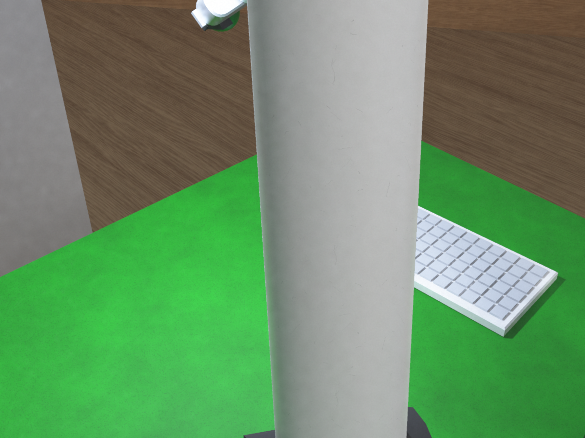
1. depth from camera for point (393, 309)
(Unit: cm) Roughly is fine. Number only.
34
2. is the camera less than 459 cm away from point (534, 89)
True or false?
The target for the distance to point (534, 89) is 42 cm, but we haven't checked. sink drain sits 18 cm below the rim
true
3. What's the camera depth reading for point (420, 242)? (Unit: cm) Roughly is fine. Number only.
89
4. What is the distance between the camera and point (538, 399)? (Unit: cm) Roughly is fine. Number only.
72
